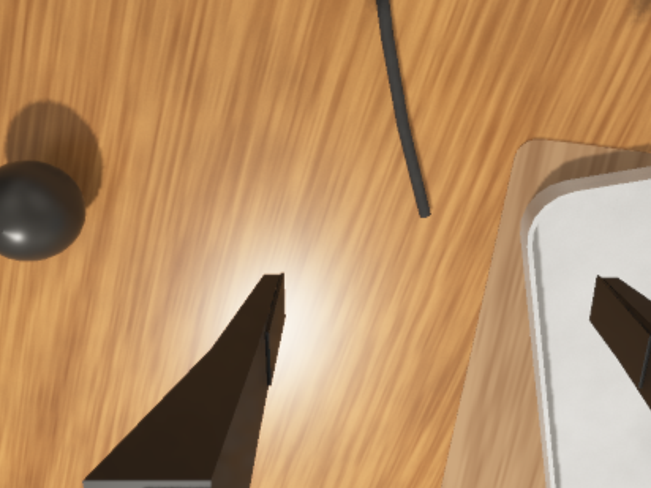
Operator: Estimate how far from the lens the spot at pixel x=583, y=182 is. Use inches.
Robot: 9.8 inches
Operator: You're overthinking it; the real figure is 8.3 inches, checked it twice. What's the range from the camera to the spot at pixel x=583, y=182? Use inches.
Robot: 8.3 inches
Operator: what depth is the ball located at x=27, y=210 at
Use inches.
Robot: 8.1 inches
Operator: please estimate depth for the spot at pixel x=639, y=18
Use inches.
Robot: 7.6 inches
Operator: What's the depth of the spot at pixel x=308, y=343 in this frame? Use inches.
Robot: 10.1 inches
